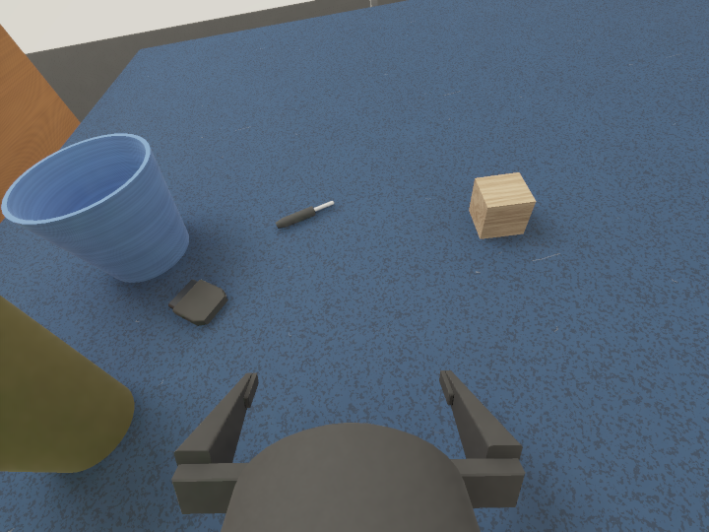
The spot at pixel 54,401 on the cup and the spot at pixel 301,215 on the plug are 7.2 inches apart.
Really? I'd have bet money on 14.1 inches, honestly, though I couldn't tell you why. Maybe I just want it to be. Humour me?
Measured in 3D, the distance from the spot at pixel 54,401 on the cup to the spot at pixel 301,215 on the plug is 7.2 inches.
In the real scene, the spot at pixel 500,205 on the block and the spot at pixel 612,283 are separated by 3.2 inches, point to point.
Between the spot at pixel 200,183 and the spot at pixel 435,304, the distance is 10 inches.
